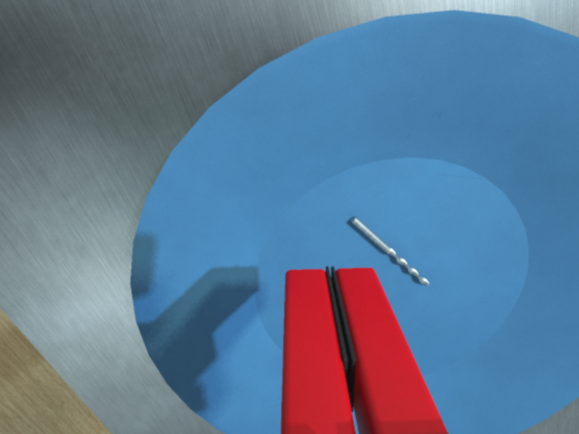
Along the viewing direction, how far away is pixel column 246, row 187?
5.3 inches
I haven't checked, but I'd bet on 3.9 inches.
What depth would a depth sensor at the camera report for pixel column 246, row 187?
5.3 inches
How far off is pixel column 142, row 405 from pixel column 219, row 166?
6.8 inches
